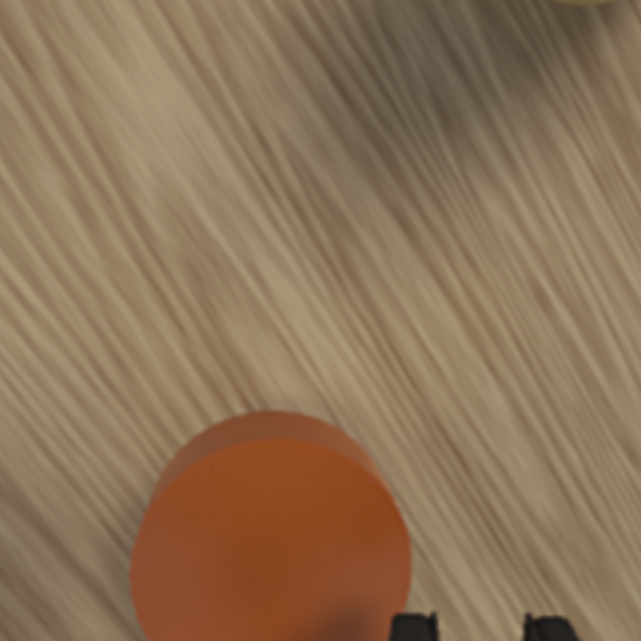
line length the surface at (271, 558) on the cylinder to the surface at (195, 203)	0.067 m
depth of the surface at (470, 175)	0.152 m
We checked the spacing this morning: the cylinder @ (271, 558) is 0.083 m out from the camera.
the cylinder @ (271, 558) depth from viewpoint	0.083 m
